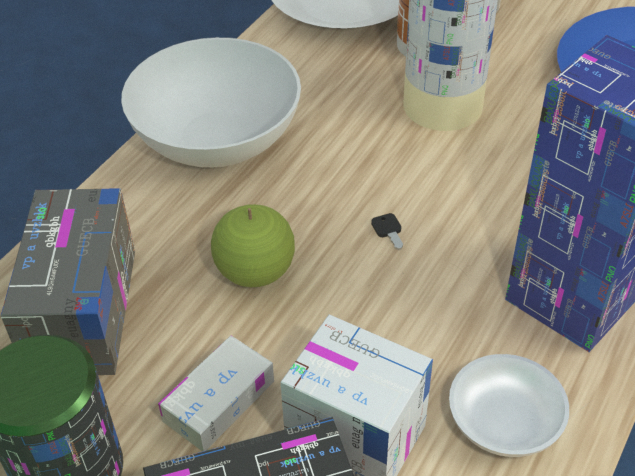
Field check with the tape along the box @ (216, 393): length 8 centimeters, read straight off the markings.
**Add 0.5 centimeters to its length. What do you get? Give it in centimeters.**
That comes to 8.5 centimeters.

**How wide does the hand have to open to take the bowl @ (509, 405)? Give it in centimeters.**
The width across the bowl @ (509, 405) works out to 8.3 centimeters.

